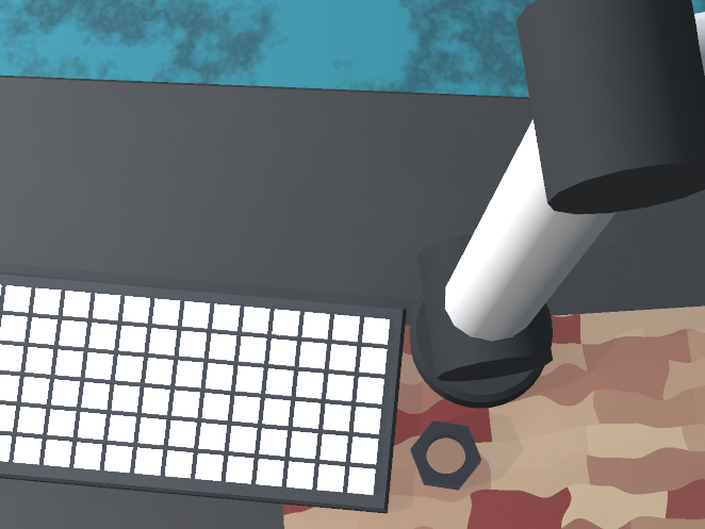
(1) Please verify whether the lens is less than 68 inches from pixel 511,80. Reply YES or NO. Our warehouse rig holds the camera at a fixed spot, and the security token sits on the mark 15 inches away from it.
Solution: NO
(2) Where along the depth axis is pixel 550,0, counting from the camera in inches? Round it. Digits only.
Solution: 29
